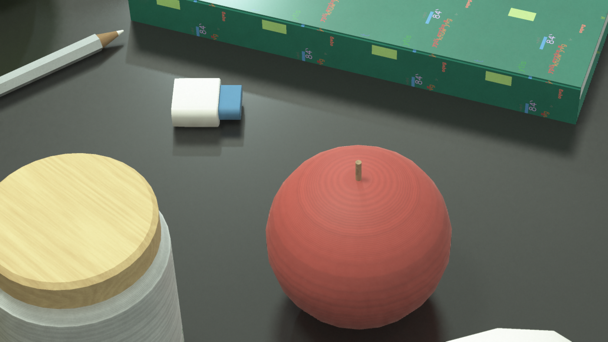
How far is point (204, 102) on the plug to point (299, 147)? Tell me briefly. Roughly 2 in.
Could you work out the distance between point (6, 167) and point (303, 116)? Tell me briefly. About 5.8 in.
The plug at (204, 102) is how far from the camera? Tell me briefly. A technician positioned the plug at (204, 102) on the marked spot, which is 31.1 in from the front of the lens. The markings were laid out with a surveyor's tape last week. It's 31.1 in away.
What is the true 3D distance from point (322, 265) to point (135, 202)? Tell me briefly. Straight line: 3.7 in.
